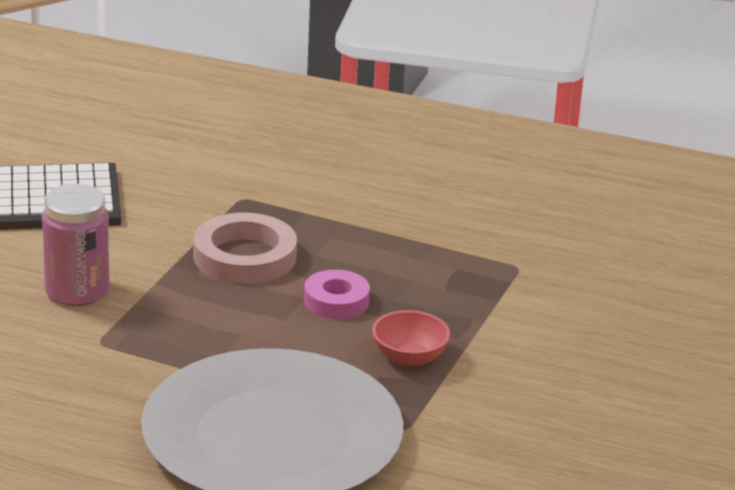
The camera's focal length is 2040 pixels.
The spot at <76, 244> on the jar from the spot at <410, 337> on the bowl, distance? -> 0.36 meters
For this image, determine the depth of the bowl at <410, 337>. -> 2.14 meters
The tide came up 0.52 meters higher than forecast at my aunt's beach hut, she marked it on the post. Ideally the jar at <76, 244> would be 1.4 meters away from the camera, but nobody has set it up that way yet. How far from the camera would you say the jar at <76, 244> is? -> 2.13 meters
